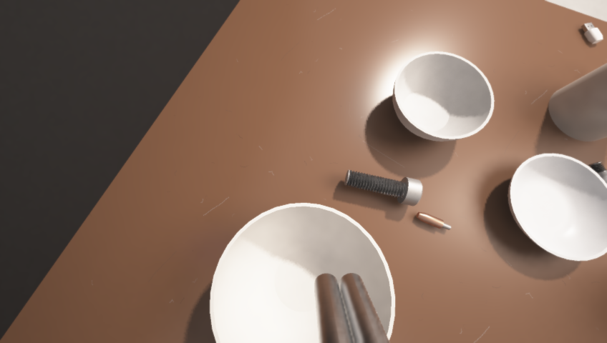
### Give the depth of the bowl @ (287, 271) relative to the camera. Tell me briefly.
261 mm or so.

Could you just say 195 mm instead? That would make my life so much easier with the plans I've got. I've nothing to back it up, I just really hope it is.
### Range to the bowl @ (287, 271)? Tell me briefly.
261 mm, roughly.

